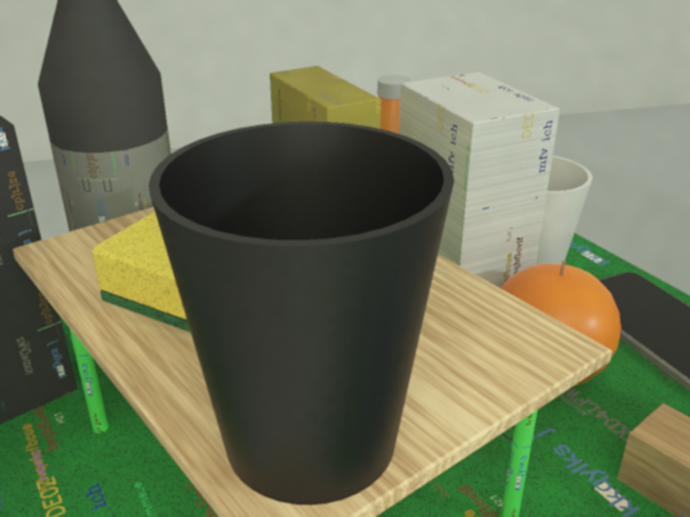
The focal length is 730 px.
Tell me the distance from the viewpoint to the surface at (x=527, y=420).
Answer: Approximately 34.9 cm.
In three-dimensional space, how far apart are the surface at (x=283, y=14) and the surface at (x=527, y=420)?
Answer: Approximately 295.5 cm.
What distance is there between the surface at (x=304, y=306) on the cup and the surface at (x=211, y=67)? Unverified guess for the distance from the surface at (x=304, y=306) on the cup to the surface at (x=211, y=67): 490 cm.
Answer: Approximately 307.8 cm.
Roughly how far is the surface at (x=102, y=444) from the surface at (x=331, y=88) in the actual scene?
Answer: Approximately 27.3 cm.
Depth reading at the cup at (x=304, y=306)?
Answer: Approximately 19.2 cm.
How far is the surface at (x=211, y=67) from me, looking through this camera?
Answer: Approximately 310.3 cm.
